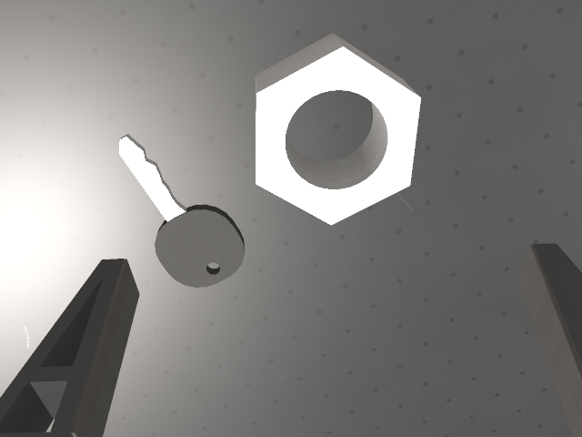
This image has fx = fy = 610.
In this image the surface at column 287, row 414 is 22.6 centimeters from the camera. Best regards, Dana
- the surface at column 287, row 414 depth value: 22.6 centimeters
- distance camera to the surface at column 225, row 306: 20.4 centimeters
